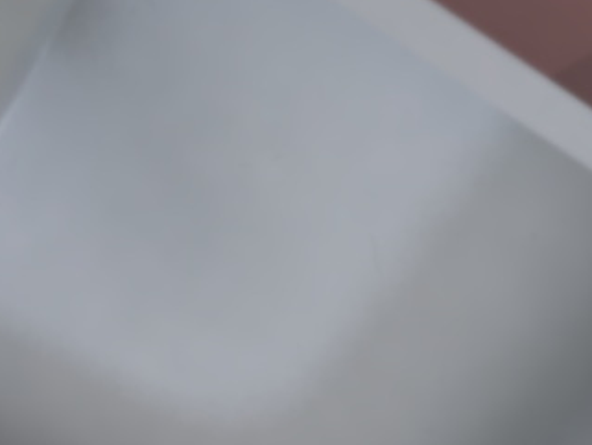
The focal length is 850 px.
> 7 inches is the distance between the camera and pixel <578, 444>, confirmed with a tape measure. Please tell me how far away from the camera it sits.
7 inches
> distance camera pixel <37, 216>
6 inches
